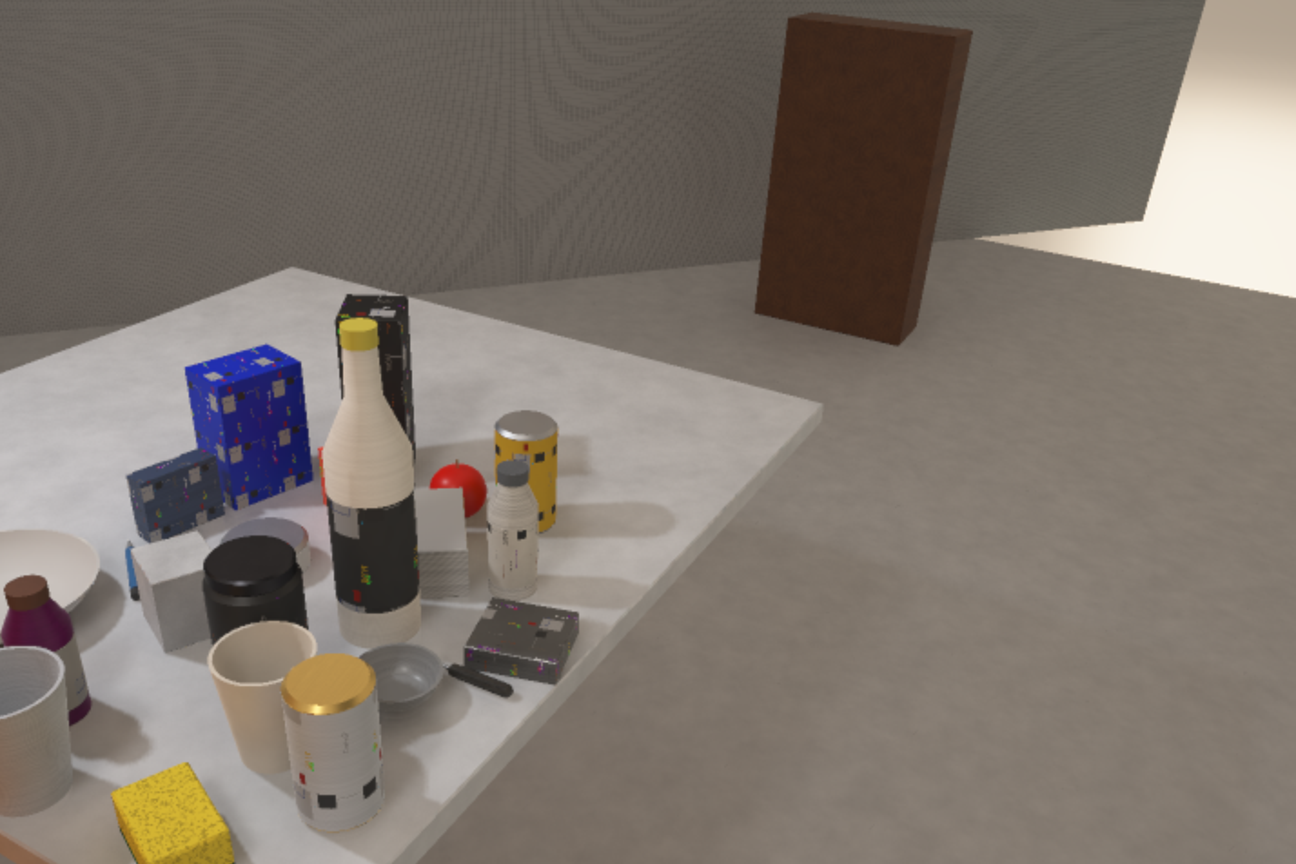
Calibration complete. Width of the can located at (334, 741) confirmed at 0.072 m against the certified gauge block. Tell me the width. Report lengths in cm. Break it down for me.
True size: about 7.2 cm (your figure)
No estimate is needed, so the answer is 7.2 cm.
